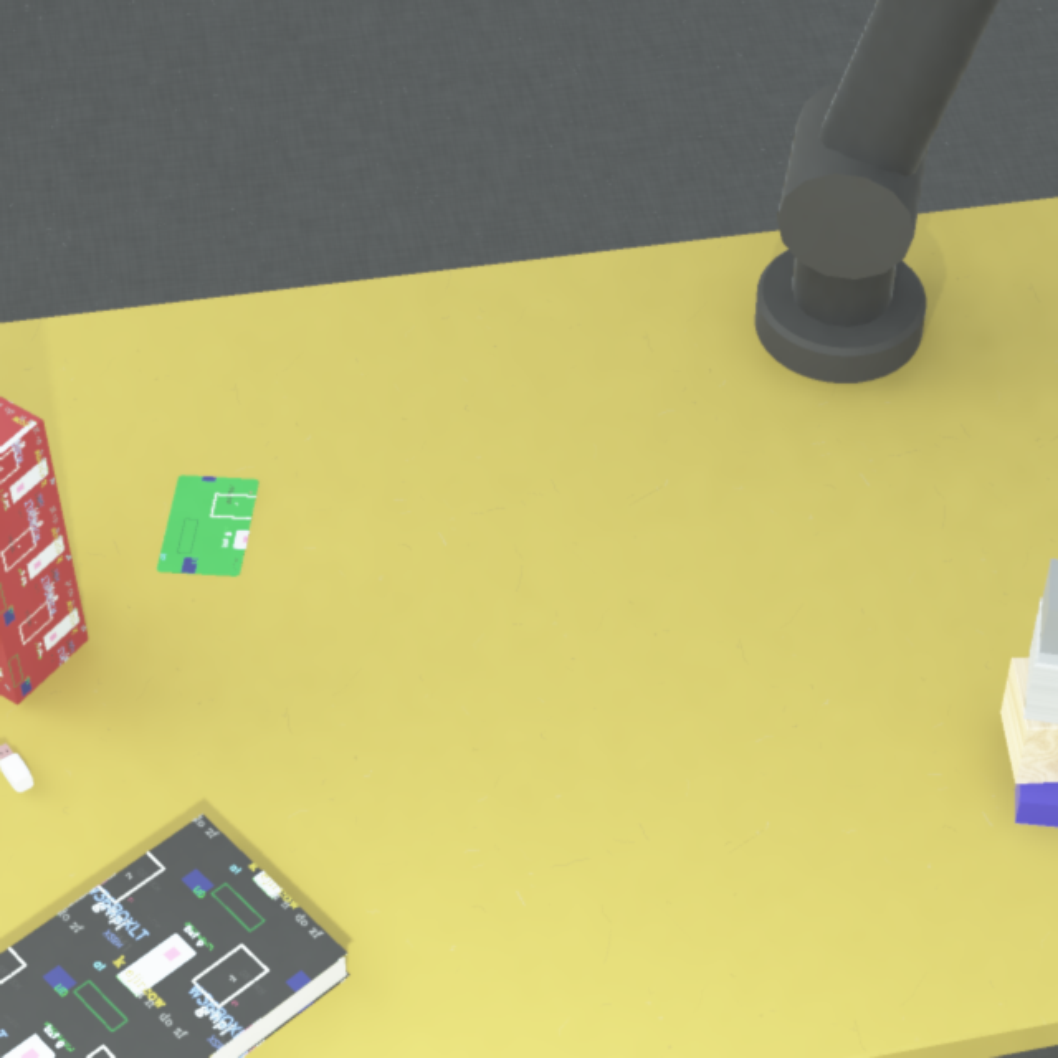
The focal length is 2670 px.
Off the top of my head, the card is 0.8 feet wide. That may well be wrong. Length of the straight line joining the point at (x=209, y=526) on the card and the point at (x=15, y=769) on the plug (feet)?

That's roughly 0.7 feet.

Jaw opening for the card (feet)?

Around 0.2 feet across.

